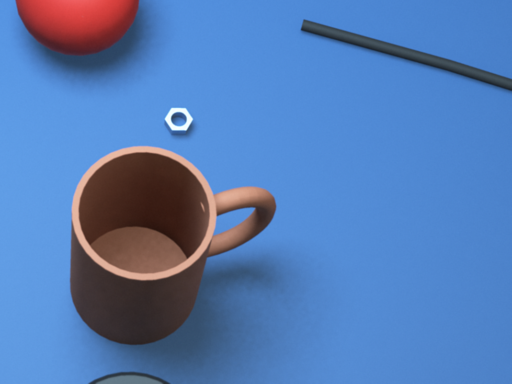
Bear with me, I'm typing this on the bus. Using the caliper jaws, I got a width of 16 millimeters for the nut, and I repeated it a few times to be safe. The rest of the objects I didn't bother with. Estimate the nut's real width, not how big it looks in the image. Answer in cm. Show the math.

Physical size = 1.6 cm (your figure)
There's nothing to calculate: the width is 1.6 cm.
